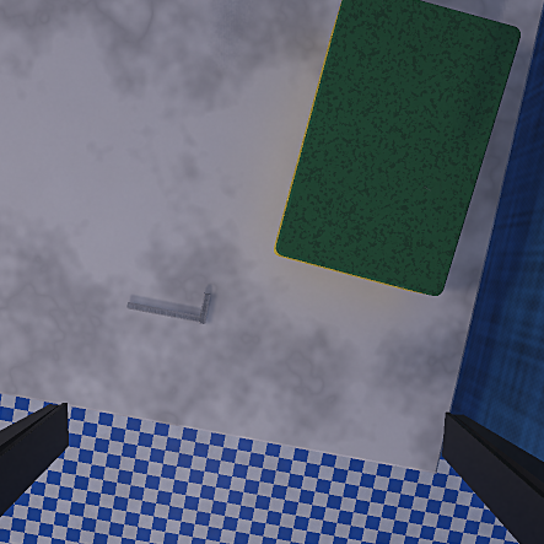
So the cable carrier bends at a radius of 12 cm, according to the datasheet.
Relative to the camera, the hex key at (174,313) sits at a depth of 19 cm.
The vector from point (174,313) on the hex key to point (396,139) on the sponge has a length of 13 cm.
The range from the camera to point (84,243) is 19 cm.
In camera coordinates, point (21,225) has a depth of 19 cm.
